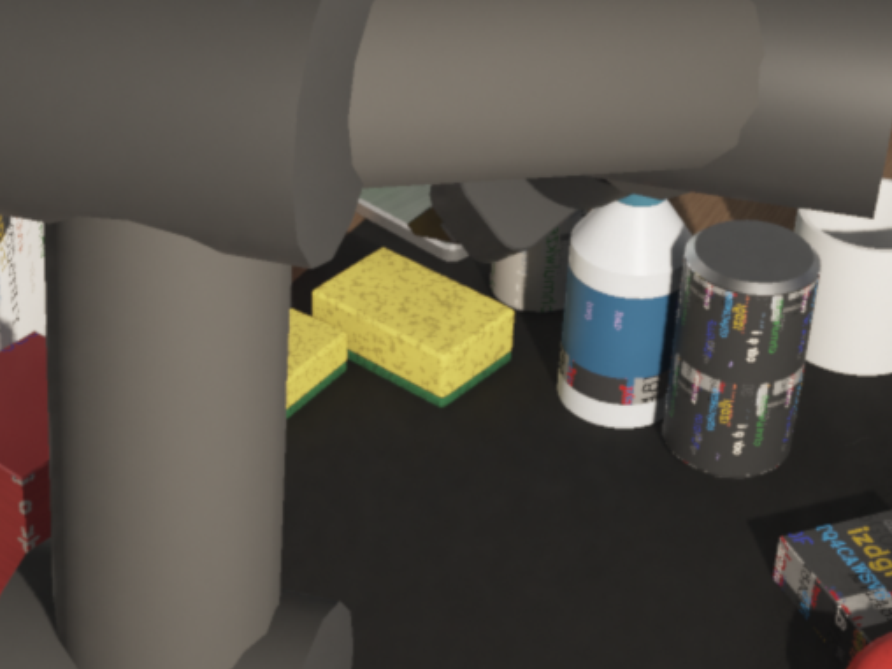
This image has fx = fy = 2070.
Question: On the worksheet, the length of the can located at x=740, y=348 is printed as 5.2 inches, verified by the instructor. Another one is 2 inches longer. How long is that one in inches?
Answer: 7.2

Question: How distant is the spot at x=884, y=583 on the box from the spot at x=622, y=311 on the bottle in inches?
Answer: 7.5

